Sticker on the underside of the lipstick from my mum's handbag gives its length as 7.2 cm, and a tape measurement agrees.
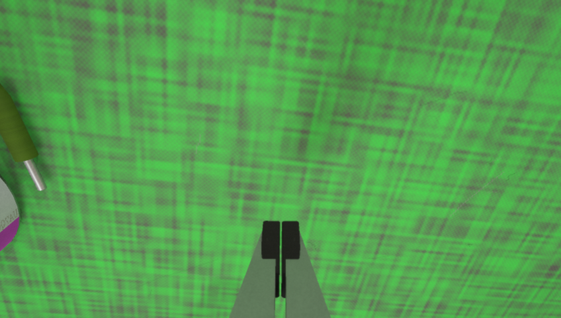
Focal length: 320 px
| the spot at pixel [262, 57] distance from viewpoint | 14.1 cm |
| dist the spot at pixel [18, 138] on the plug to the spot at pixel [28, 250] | 7.7 cm |
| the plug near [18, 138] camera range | 14.5 cm |
